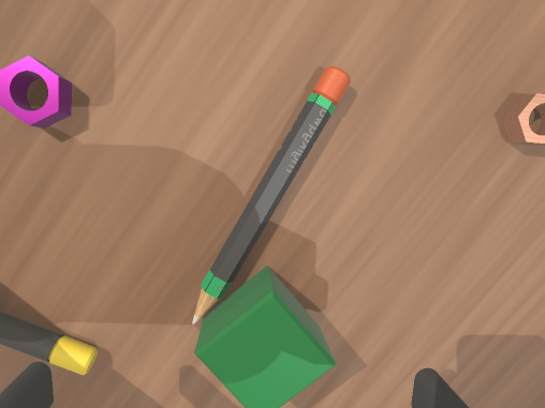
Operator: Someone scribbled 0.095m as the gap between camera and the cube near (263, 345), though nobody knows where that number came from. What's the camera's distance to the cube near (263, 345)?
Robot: 0.115m
